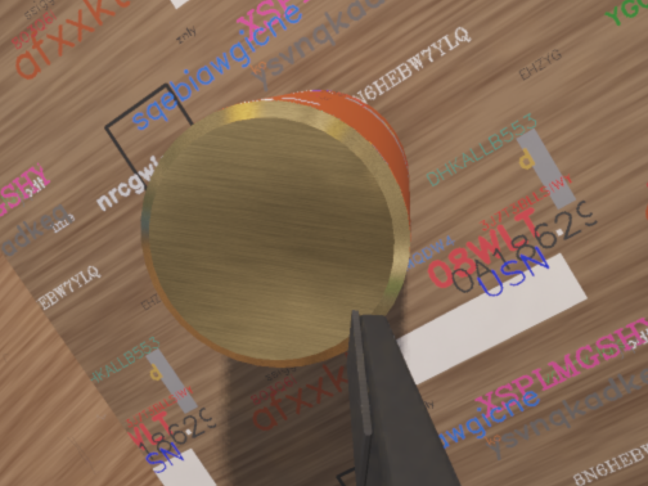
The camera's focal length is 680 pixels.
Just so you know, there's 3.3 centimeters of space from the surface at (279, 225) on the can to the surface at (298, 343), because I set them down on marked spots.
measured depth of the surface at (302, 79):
27.5 centimeters
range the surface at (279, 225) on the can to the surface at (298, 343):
3.3 centimeters
